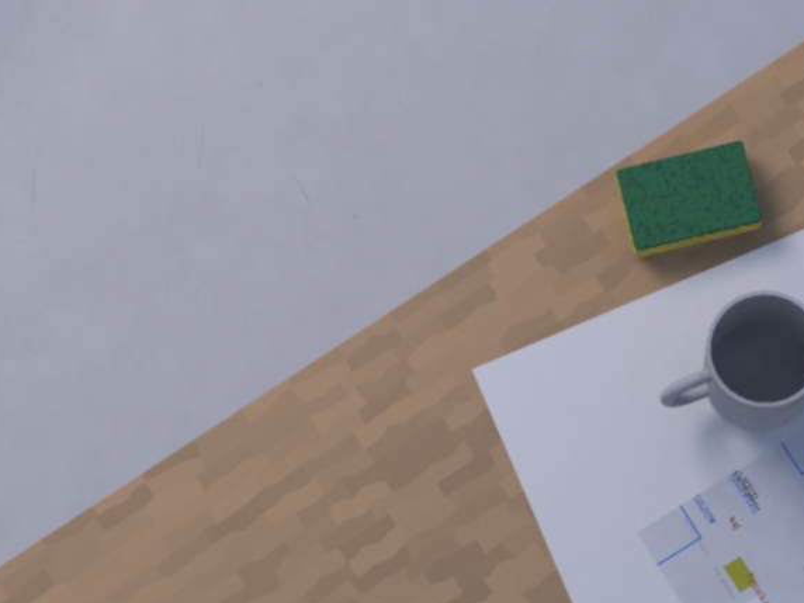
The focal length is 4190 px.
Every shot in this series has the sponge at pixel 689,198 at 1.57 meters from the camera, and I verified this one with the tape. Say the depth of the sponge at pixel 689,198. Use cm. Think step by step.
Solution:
Distance ≈ 157.0 cm, as given
No estimate is needed, so the answer is 157.0 cm.
